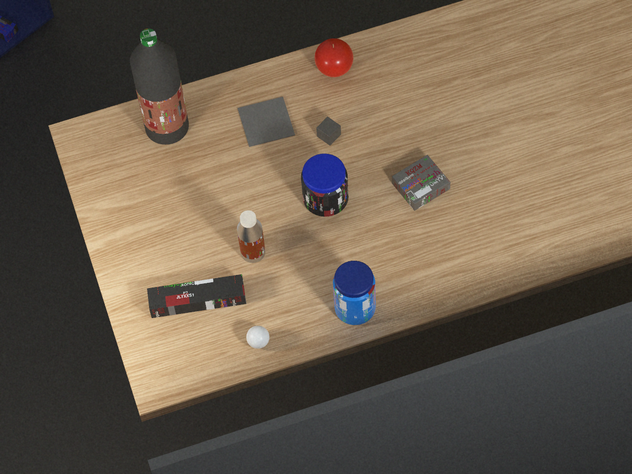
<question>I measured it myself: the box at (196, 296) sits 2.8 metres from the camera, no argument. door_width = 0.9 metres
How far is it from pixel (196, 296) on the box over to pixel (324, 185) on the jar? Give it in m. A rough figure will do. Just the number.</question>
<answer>0.3</answer>
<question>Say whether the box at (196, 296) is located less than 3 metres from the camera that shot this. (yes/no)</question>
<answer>yes</answer>
